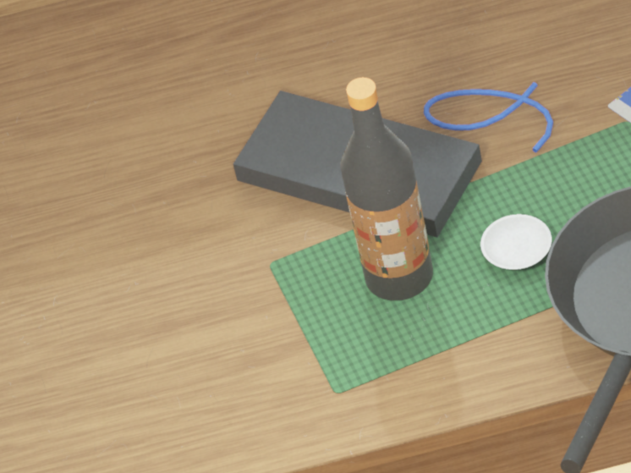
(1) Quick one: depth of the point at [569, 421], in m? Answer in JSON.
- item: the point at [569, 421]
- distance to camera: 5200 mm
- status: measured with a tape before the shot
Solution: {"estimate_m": 5.2}
